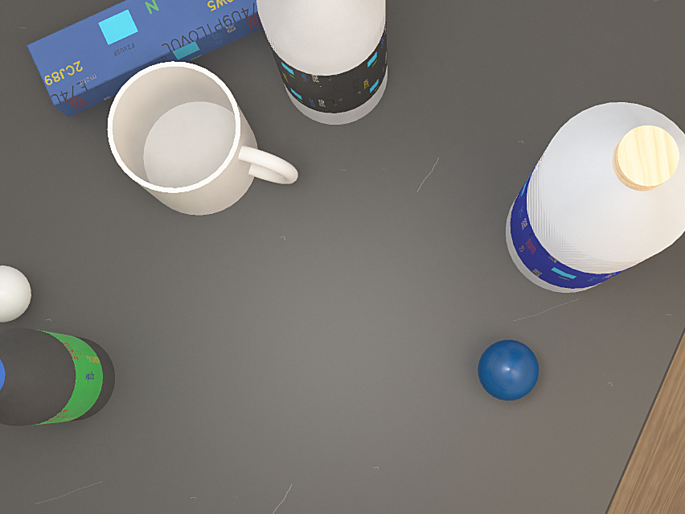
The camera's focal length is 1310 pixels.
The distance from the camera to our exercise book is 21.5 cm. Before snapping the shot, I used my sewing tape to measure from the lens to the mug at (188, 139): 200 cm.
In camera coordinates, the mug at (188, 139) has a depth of 200 cm.
